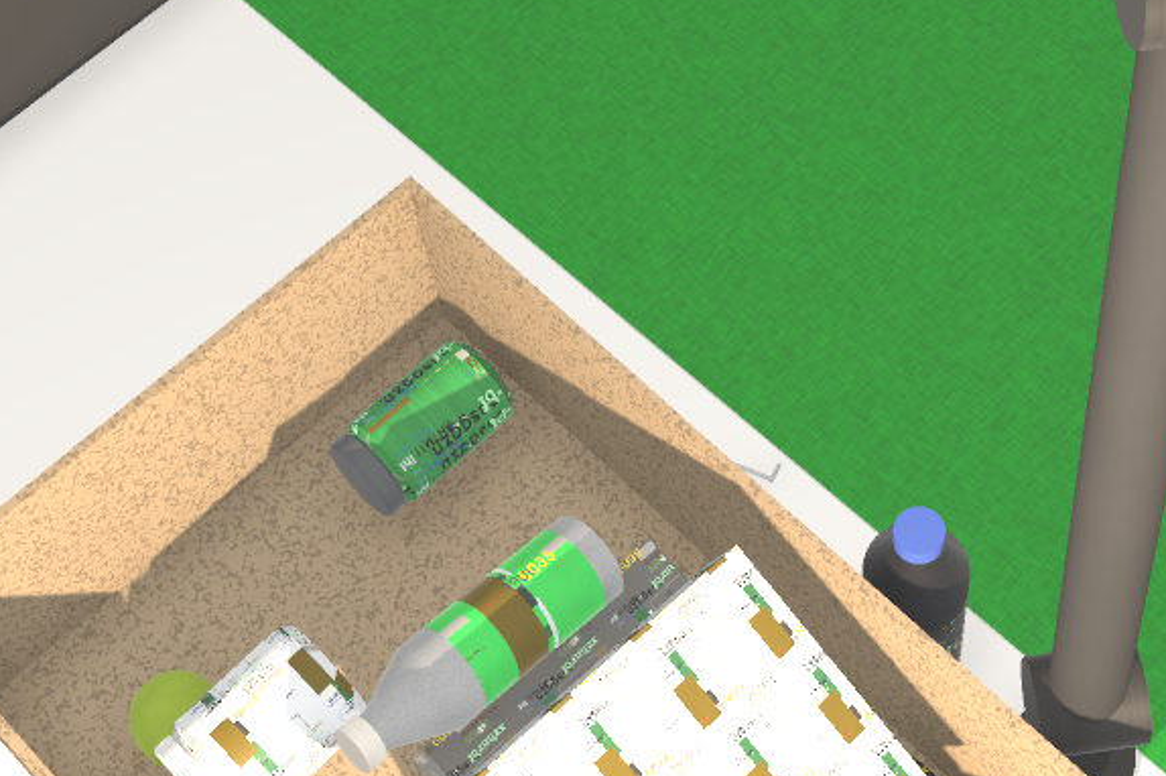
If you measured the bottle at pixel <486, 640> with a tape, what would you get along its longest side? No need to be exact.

0.2 metres

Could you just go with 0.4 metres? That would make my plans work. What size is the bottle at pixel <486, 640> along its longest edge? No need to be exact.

0.2 metres

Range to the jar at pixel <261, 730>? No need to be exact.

1.4 metres

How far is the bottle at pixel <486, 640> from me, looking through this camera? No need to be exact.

1.4 metres

